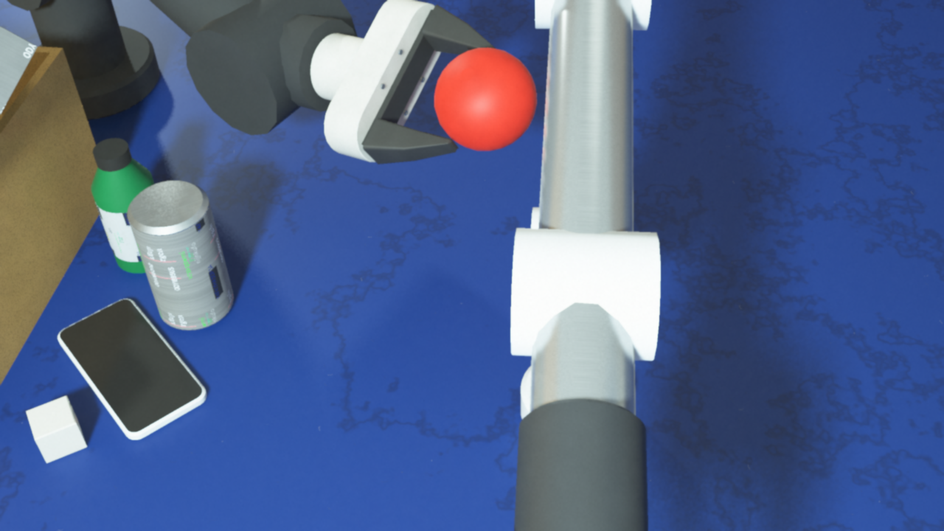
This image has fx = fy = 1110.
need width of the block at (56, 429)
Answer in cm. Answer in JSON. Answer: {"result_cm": 3.4}
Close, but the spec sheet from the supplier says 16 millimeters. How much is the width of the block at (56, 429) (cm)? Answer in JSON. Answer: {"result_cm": 1.6}
